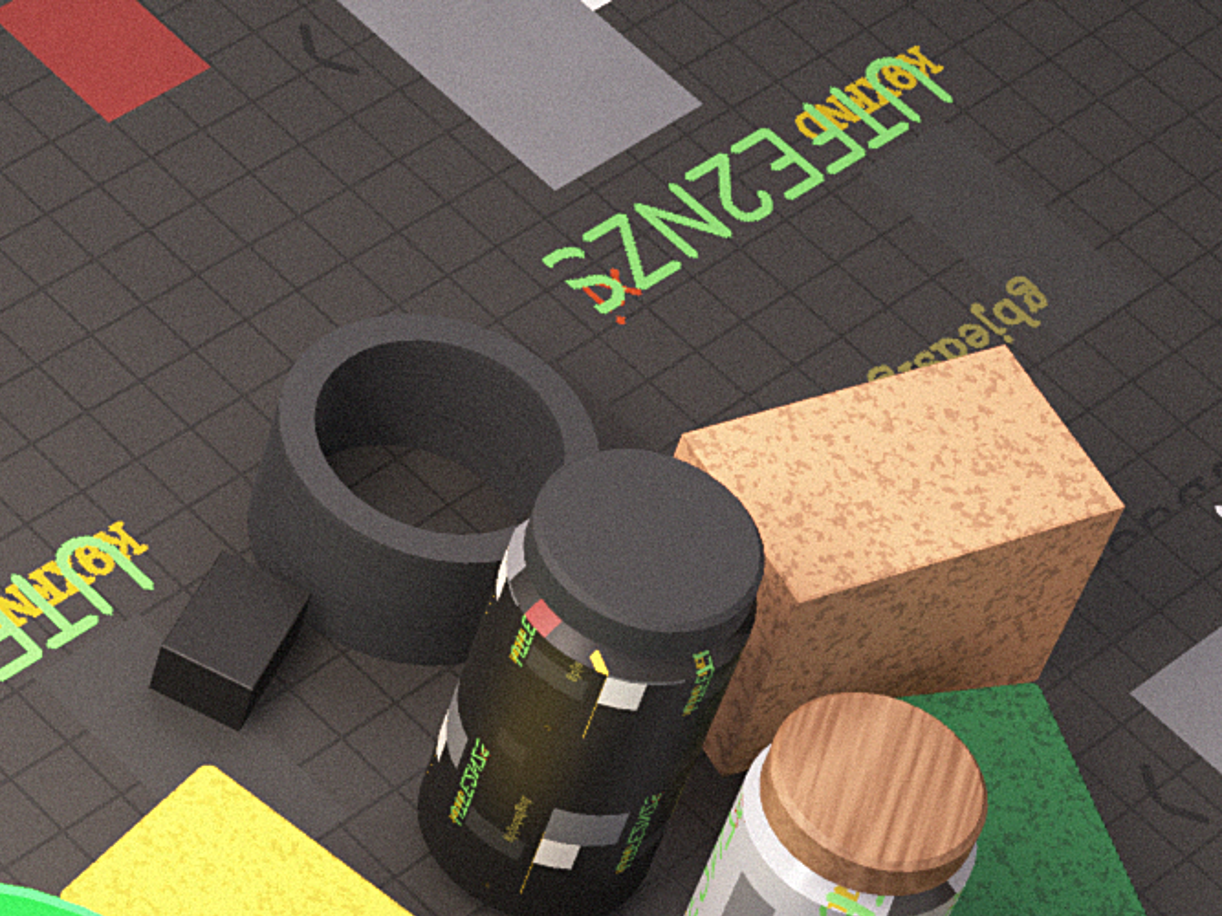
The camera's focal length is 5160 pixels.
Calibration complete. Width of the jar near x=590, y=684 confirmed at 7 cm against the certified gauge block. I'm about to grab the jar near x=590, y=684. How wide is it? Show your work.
Physical span ≈ 7.0 cm (given)
There's nothing to calculate: the width is 7.0 cm.
